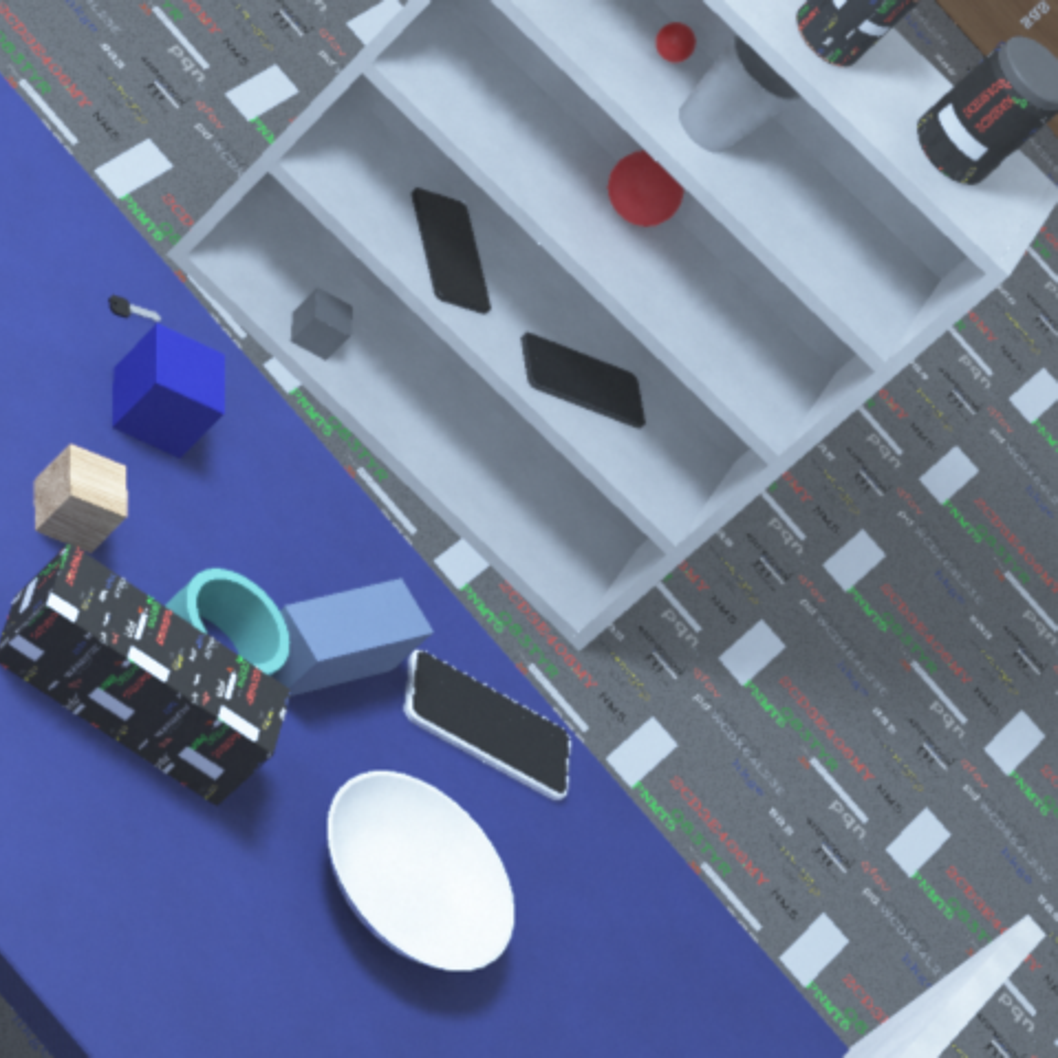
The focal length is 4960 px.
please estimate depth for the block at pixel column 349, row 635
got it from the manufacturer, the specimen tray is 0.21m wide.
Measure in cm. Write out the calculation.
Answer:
Actual size ≈ 7.0 cm
Opposite edges: (337, 593), (358, 678)
Size in the image = √((358 - 337)² + (678 - 593)²) = 88 px
Distance = focal length × actual size / size in the image = 4960 × 7.0 / 88 = 394.5 cm
